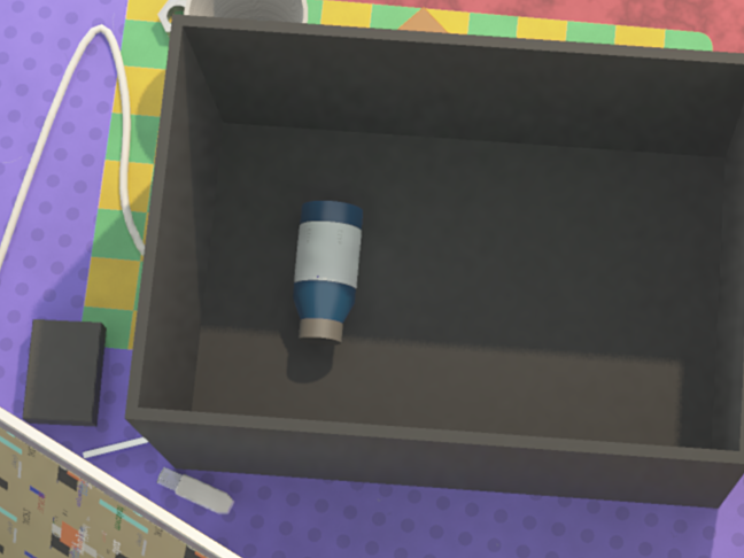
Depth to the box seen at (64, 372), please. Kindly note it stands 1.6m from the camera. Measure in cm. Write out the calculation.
Depth ≈ 160.0 cm (from the question)
No estimate is needed, so the answer is 160.0 cm.
